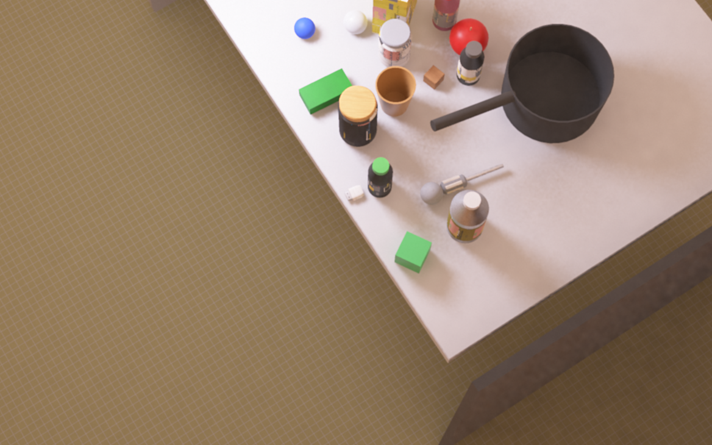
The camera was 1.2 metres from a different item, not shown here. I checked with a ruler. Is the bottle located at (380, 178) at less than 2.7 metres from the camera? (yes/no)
Yes
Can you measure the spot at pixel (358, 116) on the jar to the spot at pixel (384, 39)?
About 0.2 metres
